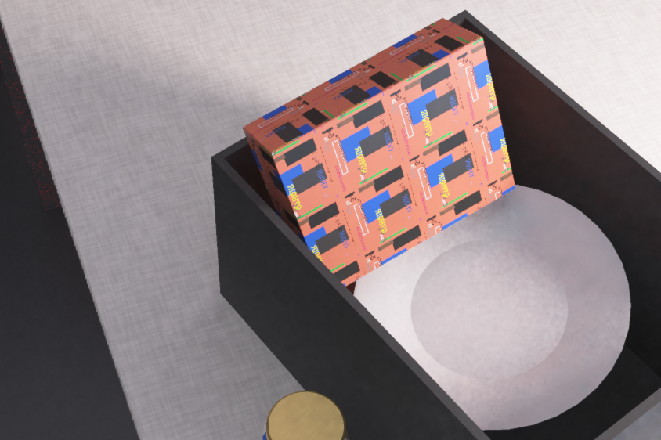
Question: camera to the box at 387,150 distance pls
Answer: 0.89m

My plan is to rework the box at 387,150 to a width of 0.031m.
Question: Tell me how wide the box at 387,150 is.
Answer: 0.213m

